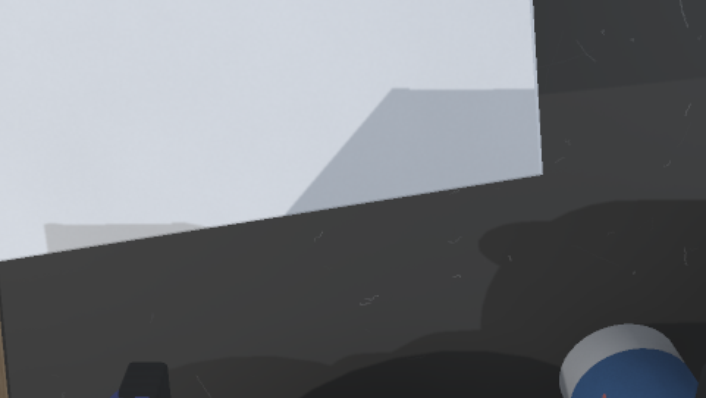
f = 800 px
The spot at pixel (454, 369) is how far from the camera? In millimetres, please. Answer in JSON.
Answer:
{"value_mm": 306}
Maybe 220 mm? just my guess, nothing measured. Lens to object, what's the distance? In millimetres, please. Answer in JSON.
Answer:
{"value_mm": 306}
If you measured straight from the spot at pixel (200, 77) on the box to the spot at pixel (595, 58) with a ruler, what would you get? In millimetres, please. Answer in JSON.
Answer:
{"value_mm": 148}
